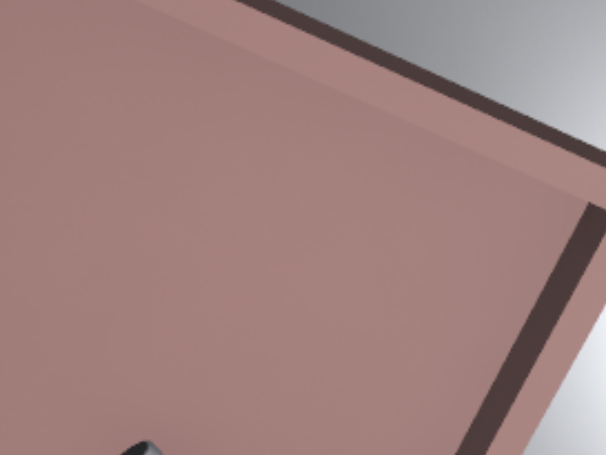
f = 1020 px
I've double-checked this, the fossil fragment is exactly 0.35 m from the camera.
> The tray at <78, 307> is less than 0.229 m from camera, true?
yes
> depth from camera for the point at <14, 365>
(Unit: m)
The distance from the camera to the point at <14, 365> is 0.192 m.
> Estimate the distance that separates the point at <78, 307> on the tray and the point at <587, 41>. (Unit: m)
From the point at <78, 307> on the tray to the point at <587, 41> it is 0.101 m.
